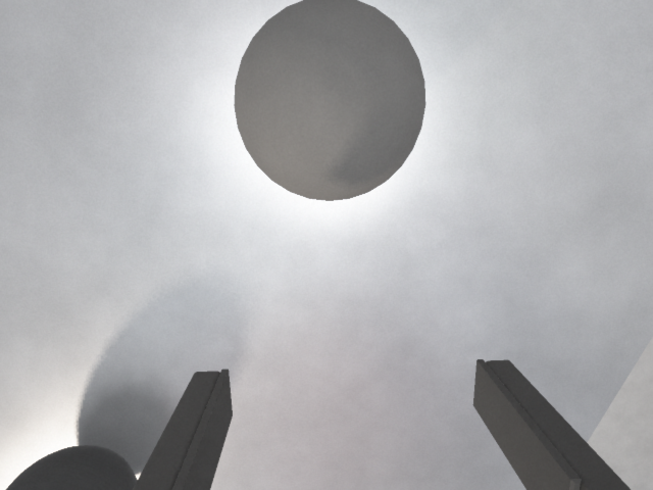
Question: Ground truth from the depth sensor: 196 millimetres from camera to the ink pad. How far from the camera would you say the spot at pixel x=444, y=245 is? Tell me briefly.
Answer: Relative to the camera, the spot at pixel x=444, y=245 sits at a depth of 188 millimetres.

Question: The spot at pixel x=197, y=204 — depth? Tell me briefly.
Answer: Along the camera's viewing axis, the spot at pixel x=197, y=204 is 181 millimetres out.

